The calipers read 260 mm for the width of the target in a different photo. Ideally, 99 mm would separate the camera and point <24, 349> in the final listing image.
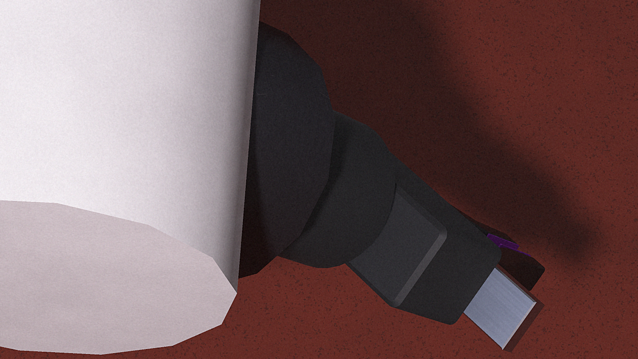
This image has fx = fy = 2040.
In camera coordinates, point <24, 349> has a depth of 564 mm.
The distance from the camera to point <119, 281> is 515 mm.
